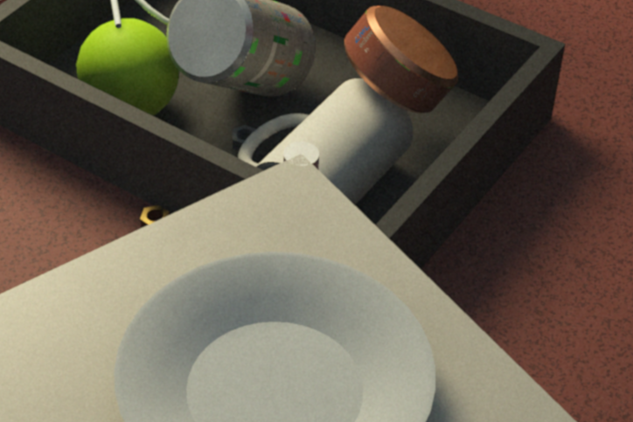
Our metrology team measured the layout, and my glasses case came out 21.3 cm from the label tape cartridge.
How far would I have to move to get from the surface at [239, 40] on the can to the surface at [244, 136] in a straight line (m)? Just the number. 0.099
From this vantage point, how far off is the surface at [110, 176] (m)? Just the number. 1.097
